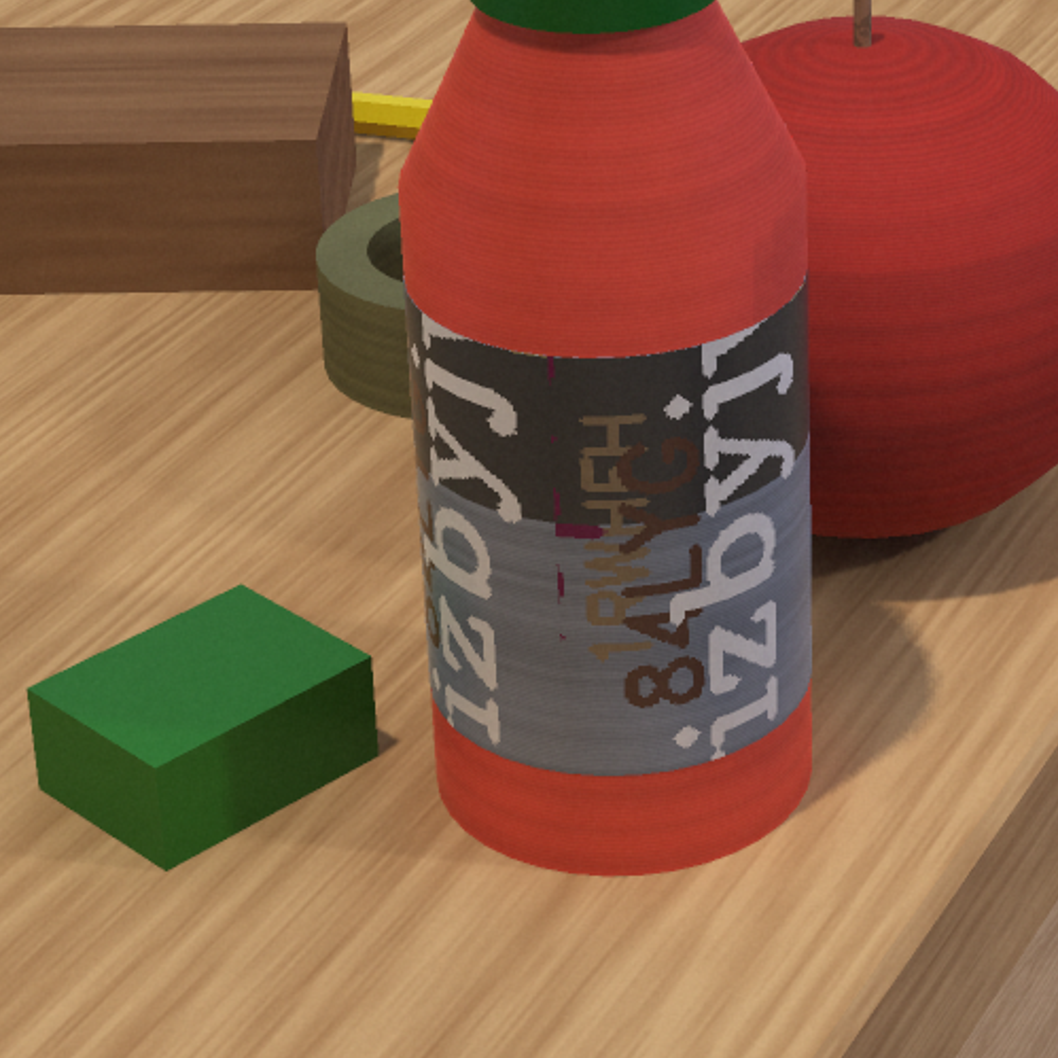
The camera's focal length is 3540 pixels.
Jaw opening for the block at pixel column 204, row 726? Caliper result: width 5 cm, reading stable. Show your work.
Actual span = 5.0 cm, as given
There's nothing to calculate: the width is 5.0 cm.
